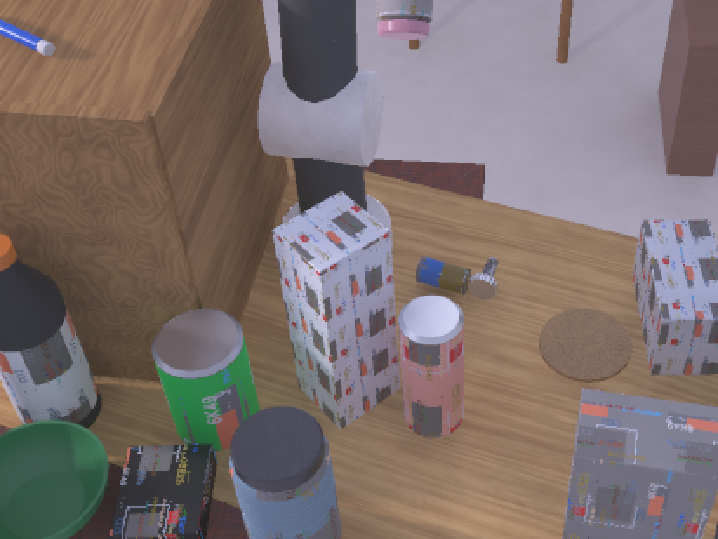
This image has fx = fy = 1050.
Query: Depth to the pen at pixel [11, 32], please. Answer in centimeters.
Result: 83.7
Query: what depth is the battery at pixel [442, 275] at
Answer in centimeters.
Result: 102.6
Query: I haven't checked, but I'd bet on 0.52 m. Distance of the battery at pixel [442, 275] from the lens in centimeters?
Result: 102.6
